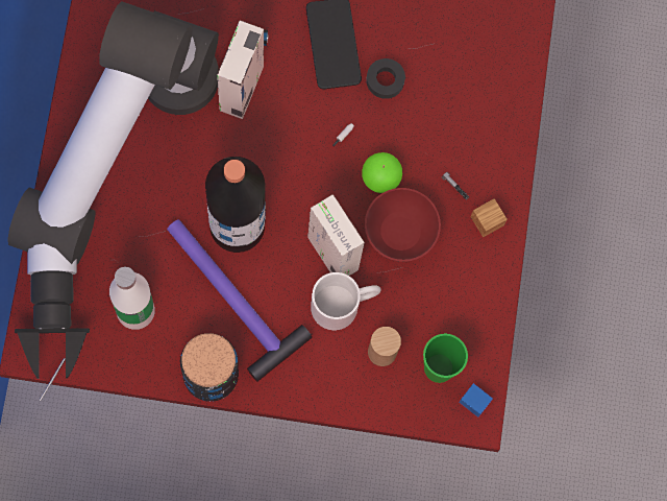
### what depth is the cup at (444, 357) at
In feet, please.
9.3

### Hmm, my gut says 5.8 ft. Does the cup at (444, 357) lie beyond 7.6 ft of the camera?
yes

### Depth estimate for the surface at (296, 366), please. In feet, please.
9.3

